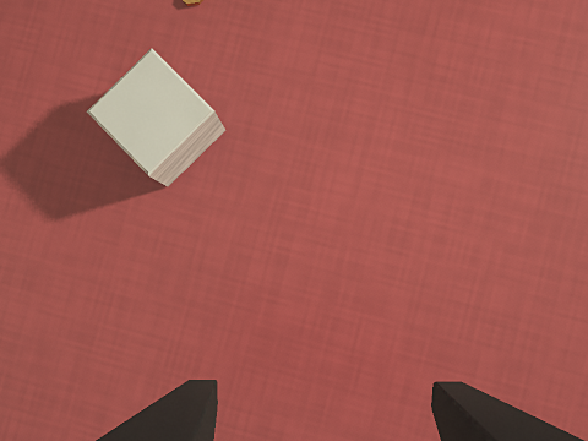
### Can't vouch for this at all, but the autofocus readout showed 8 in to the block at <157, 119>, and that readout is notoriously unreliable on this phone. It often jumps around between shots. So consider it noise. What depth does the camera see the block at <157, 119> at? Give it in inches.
7 in or so.

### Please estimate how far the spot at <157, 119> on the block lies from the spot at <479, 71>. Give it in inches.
Estimated: 4 in.

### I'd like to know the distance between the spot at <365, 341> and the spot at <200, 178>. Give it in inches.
About 3 in, straight-line.

